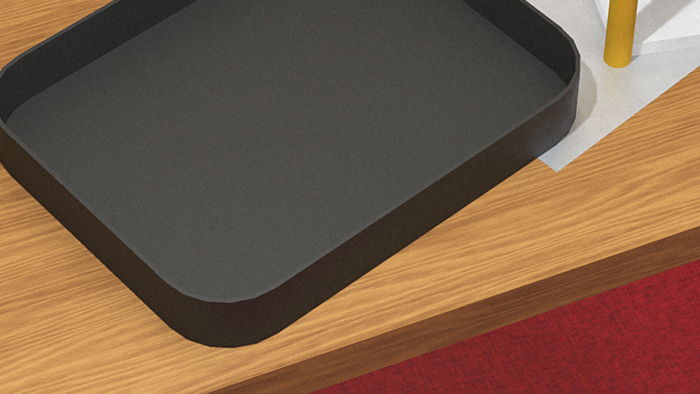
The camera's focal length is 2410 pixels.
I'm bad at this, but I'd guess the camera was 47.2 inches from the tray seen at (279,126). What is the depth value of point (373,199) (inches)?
44.7 inches
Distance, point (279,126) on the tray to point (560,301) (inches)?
6.3 inches
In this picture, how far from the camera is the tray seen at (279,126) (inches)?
45.9 inches
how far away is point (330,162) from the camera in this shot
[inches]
45.3 inches
